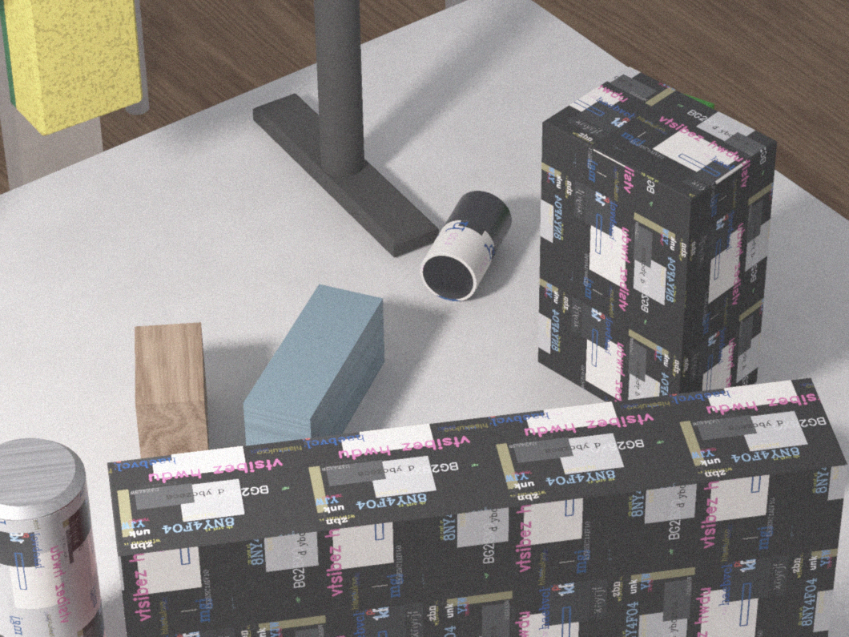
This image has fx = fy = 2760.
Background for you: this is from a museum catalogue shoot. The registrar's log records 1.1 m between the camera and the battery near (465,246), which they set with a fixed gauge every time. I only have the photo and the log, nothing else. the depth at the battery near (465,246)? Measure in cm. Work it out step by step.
Distance ≈ 110.0 cm (as stated)
There's nothing to calculate: the depth is 110.0 cm.
